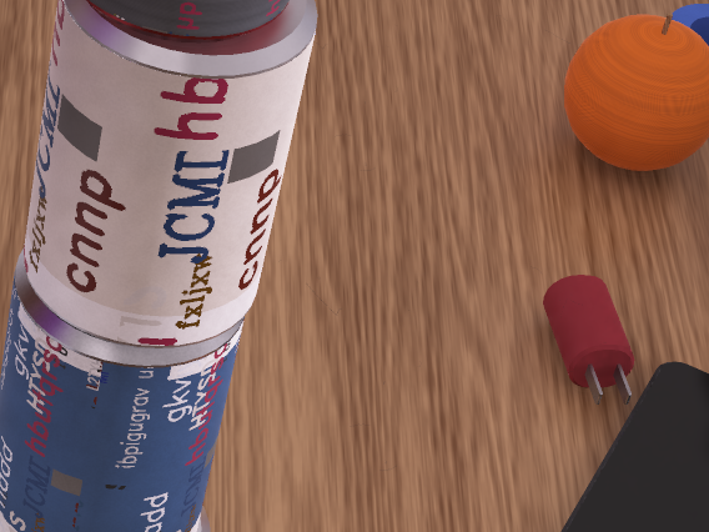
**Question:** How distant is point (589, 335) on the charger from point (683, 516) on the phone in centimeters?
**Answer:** 9.3

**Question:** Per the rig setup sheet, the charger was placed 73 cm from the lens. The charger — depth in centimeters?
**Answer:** 73

